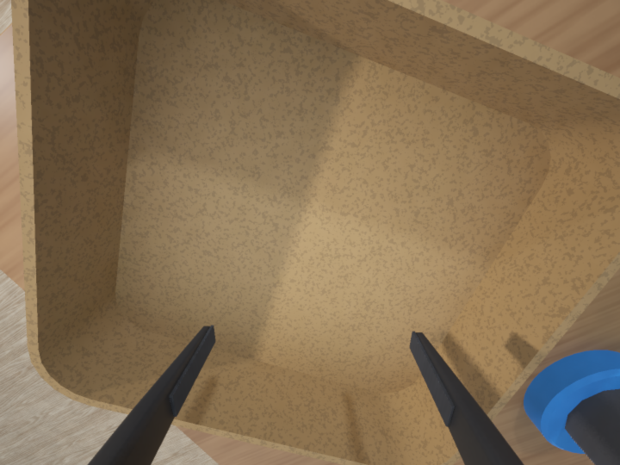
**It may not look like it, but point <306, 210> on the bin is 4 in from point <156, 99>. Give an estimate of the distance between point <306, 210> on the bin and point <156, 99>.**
That's given as 4 in.

